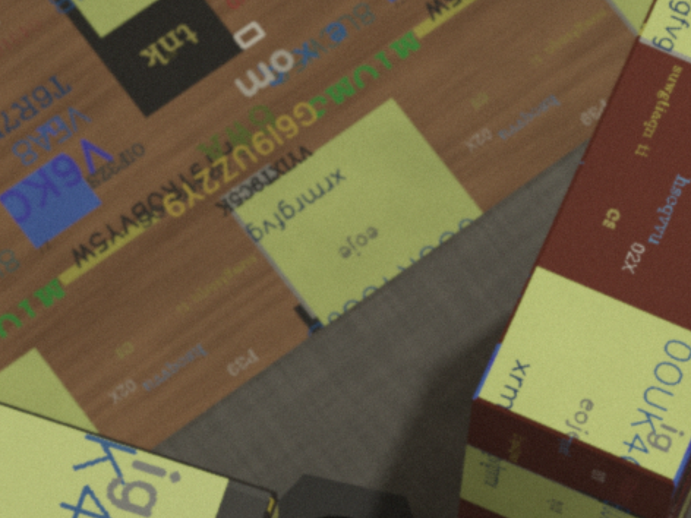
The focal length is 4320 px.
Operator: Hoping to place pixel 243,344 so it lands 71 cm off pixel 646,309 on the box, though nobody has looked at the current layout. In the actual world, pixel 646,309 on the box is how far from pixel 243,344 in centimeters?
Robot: Measured point to point, pixel 646,309 on the box and pixel 243,344 are 91.8 cm apart.
